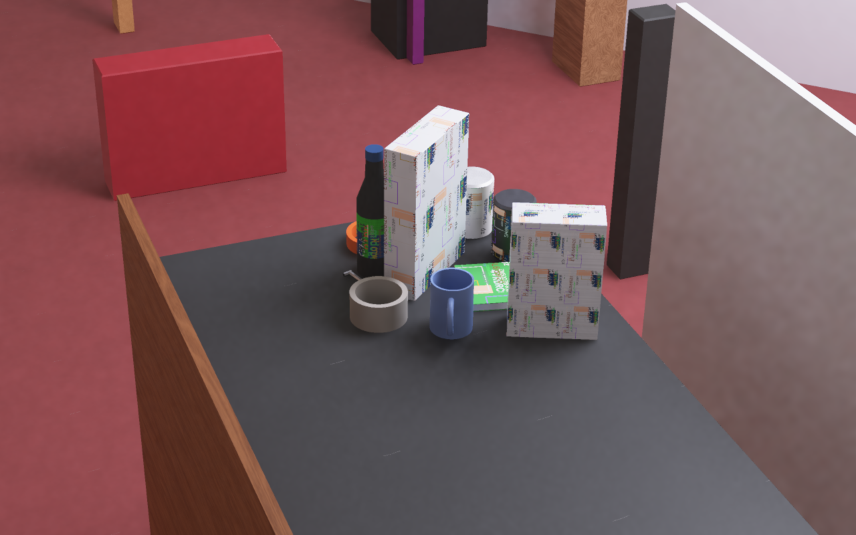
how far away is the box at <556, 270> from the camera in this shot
Close to 8.1 feet.
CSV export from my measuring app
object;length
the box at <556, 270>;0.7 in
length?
About 0.7 feet, going by the photo. Is 0.7 in a typo?
